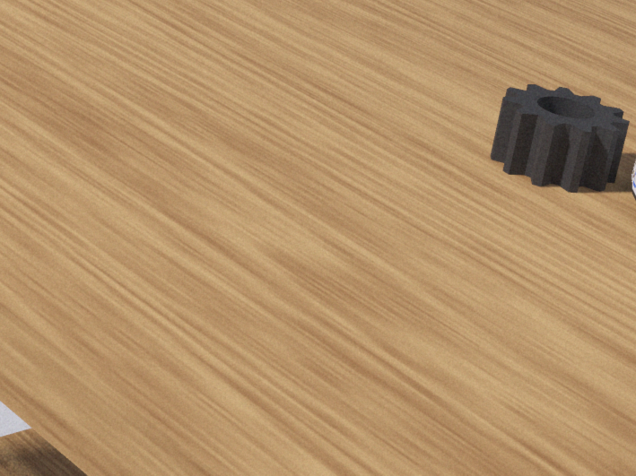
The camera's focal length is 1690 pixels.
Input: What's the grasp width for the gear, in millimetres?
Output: 27 millimetres
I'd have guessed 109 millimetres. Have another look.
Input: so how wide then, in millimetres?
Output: 27 millimetres
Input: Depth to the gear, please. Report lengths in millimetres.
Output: 351 millimetres
